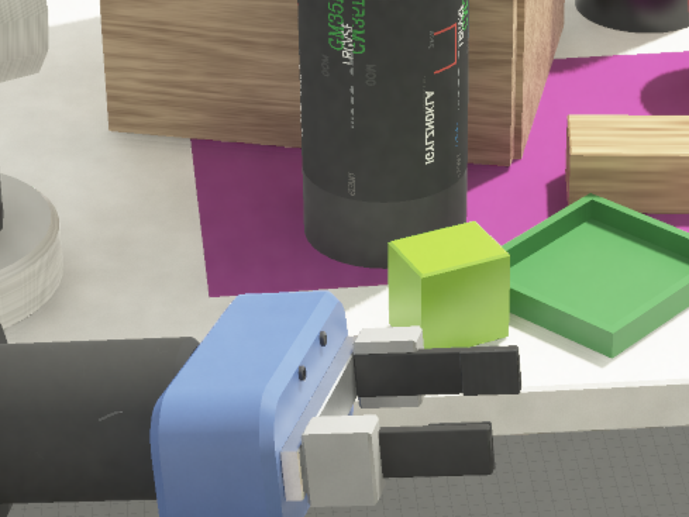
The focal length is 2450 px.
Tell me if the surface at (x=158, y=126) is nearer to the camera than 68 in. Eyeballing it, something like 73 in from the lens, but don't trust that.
Yep.

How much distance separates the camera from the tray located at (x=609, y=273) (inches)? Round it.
~50 in.

